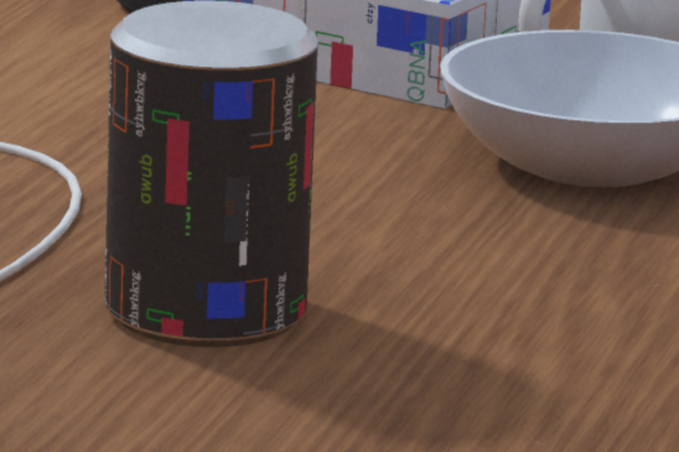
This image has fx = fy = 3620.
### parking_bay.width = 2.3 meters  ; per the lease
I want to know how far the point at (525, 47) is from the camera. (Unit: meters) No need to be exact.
1.5 meters

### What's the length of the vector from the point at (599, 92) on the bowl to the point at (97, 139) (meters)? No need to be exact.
0.2 meters

